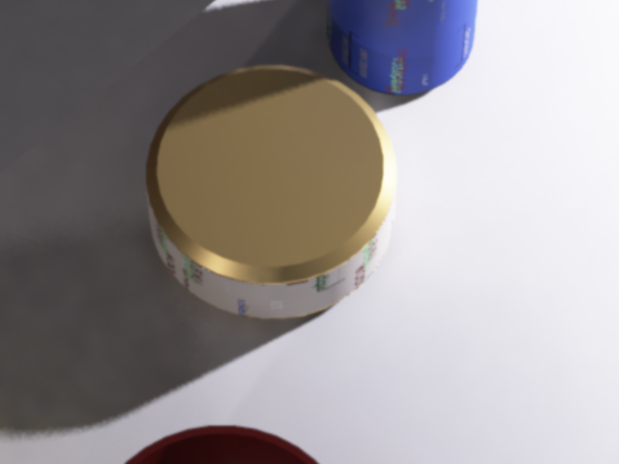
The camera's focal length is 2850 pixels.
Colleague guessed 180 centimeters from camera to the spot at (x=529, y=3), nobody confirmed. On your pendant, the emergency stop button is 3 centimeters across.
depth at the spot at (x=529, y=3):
103 centimeters
